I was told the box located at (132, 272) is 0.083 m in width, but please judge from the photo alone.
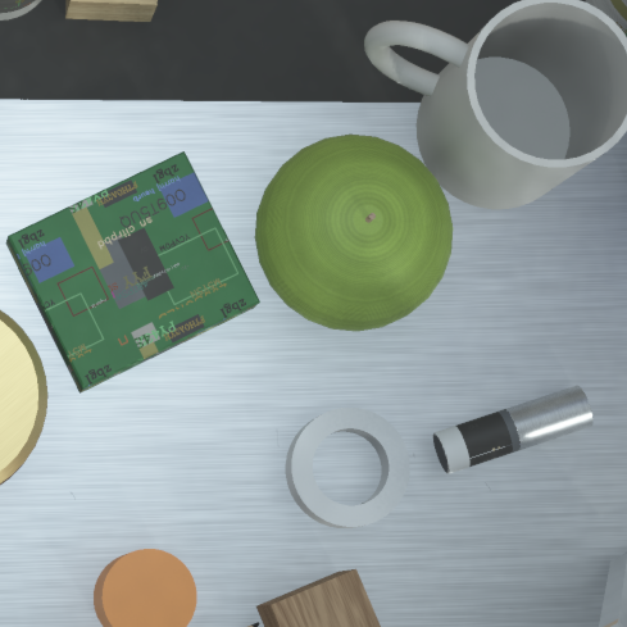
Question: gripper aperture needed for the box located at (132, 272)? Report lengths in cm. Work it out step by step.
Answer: Distance from the camera ≈ 118.6 cm
Edge pixels: (41, 315), (222, 227)
Size in pixels = √((222 − 41)² + (315 − 227)²) = 201 px
Focal length ≈ 2860 px
Physical size = distance from the camera × size in pixels ÷ focal length = 118.6 × 201 ÷ 2860 = 8.3 cm
